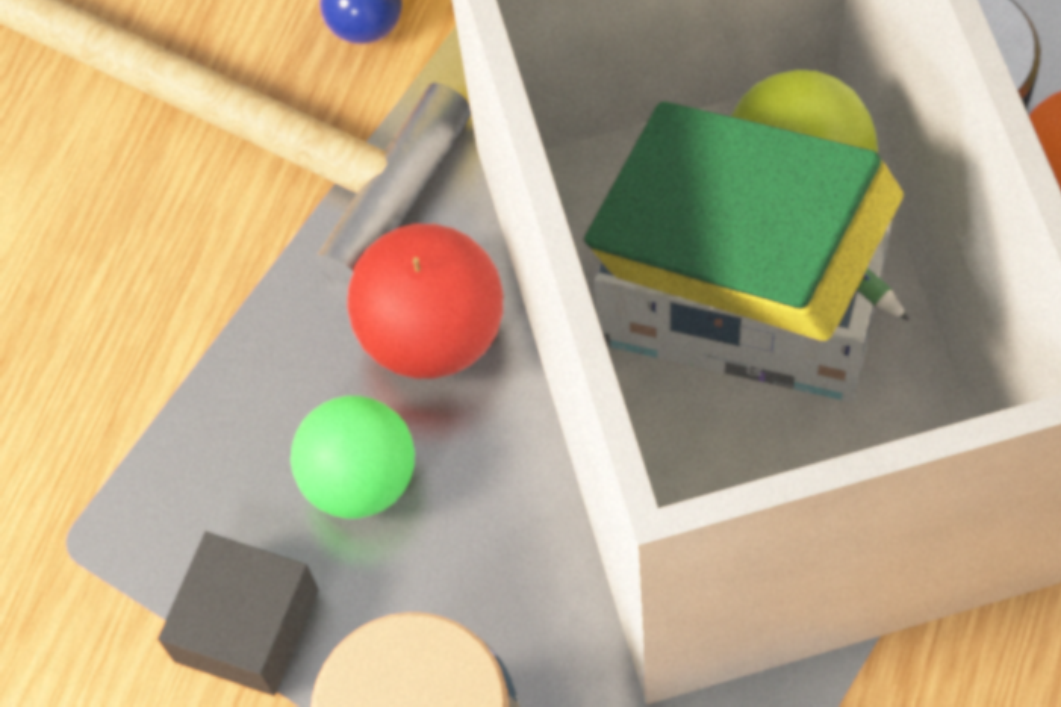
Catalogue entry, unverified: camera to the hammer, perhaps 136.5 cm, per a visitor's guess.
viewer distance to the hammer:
113.1 cm.
